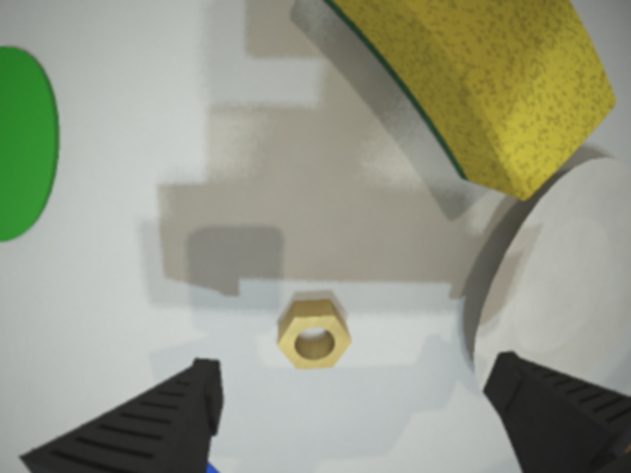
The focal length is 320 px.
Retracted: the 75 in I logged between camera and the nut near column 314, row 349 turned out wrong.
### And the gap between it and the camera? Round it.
about 5 in

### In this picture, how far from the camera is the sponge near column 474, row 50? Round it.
about 3 in

